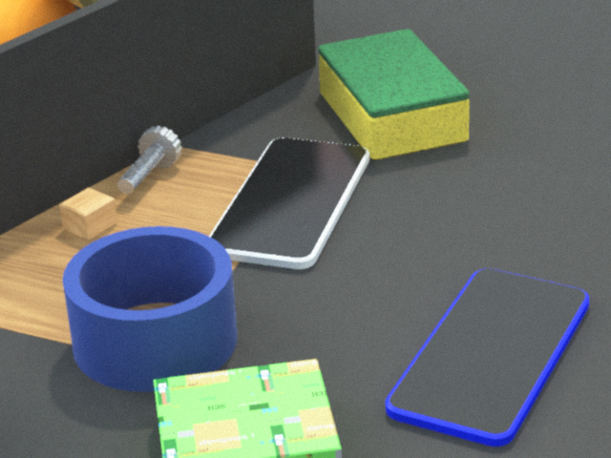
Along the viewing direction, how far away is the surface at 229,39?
About 1.11 metres.
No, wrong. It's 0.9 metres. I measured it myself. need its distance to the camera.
0.9 metres.
